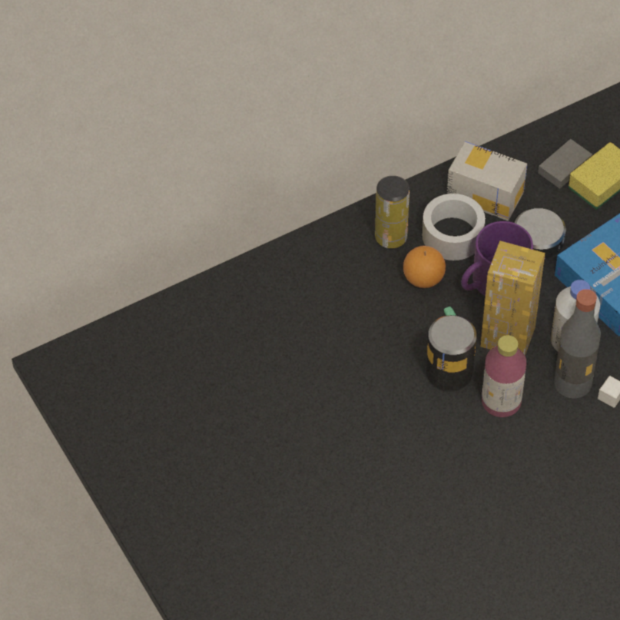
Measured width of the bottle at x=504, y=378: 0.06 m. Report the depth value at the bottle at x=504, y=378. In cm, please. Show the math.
Actual size = 6.0 cm (your figure)
Opposite edges: (484, 373), (524, 378)
Size in the image = sqrt((524 - 484)^2 + (378 - 373)^2) = 40 px
Focal length ≈ 2240 px
Distance = focal length * actual size / size in the image = 2240 * 6.0 / 40 = 336.0 cm
